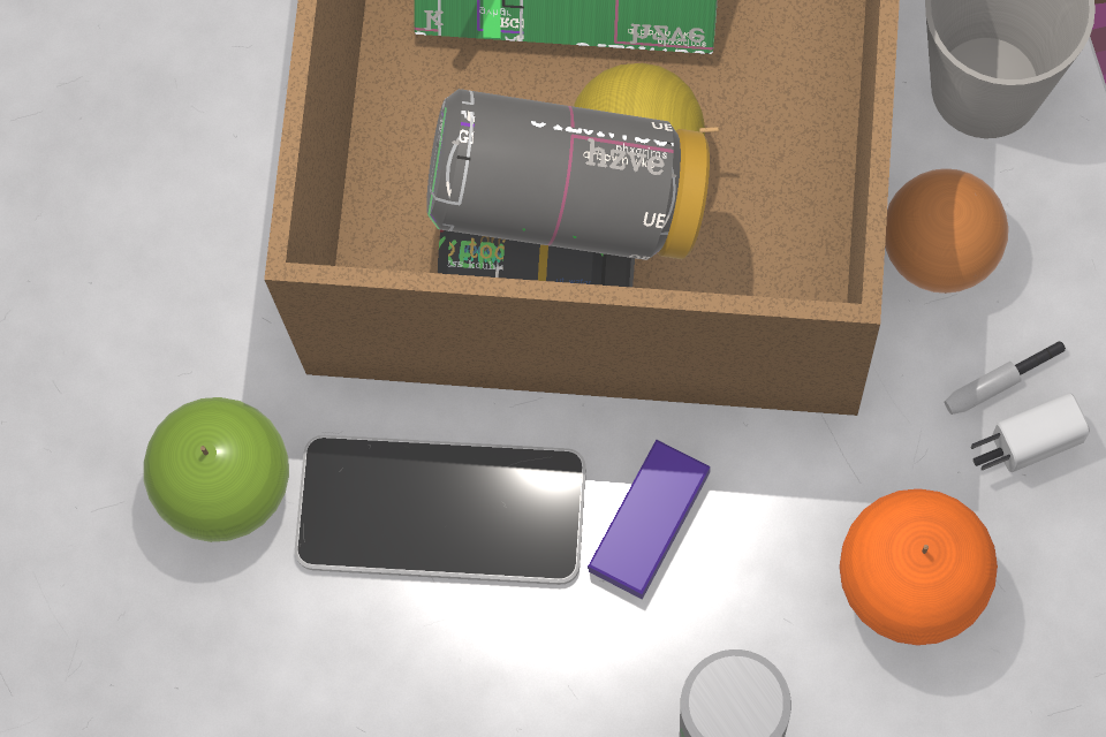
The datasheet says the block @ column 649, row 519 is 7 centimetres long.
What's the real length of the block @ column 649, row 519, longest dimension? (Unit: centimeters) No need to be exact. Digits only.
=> 7
